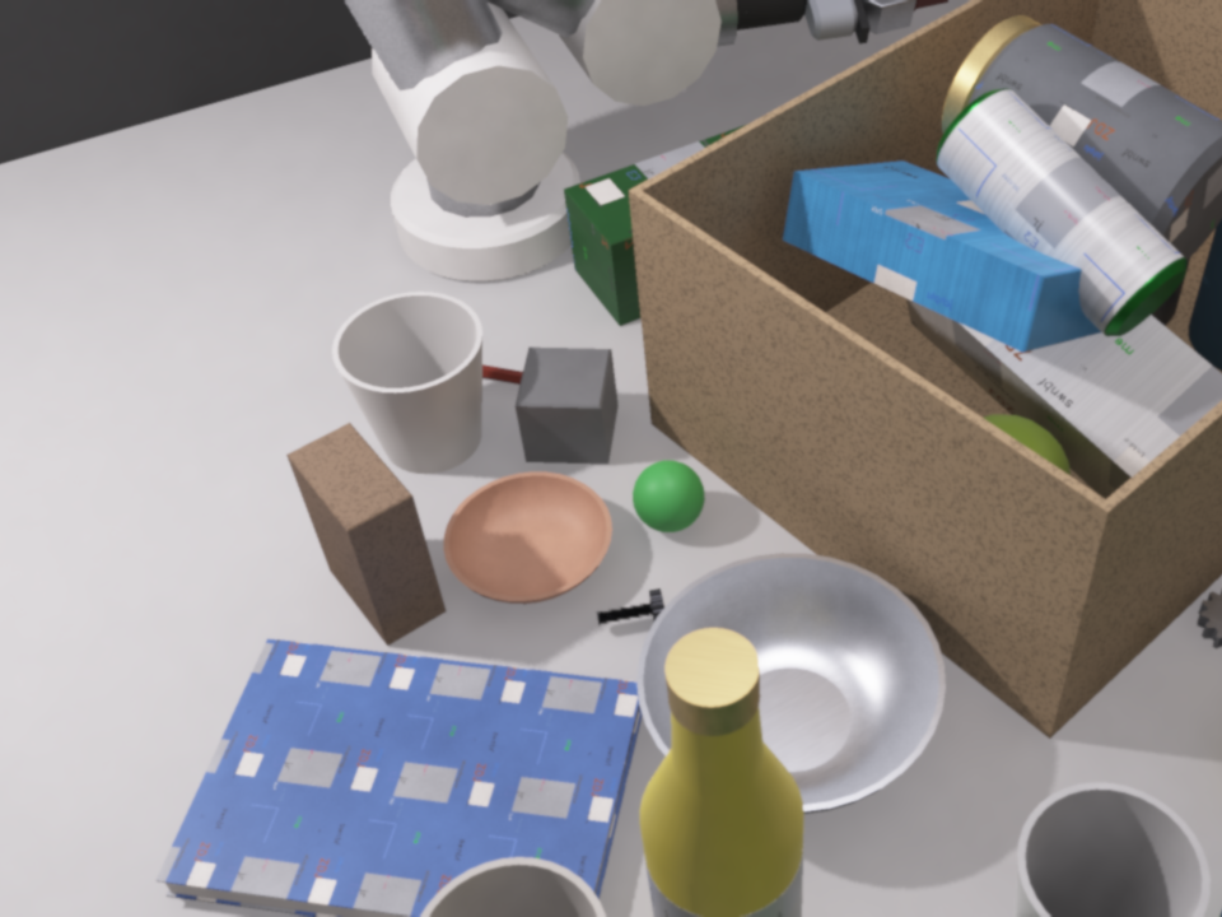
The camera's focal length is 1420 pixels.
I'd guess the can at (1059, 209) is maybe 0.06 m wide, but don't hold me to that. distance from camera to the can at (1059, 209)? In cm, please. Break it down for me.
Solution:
Actual size: about 4.9 cm
Edge pixels: (1025, 244), (1097, 172)
Size in the image = sqrt((1097 - 1025)^2 + (244 - 172)^2) = 102 px
Distance from the camera = focal length * actual size / size in the image = 1420 * 4.9 / 102 = 68.2 cm
